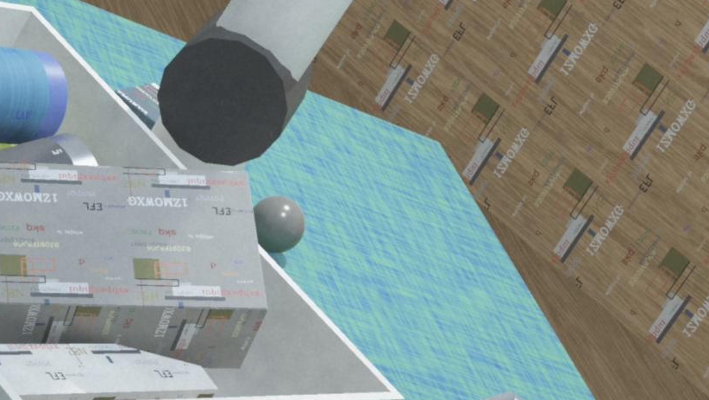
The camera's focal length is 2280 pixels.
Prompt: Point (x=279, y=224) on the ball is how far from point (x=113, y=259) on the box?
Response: About 45 centimetres.

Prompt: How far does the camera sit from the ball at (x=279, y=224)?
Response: Roughly 167 centimetres.

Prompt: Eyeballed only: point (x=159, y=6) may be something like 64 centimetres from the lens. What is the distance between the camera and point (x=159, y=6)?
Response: Roughly 487 centimetres.

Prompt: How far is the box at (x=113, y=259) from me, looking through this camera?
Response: Close to 123 centimetres.

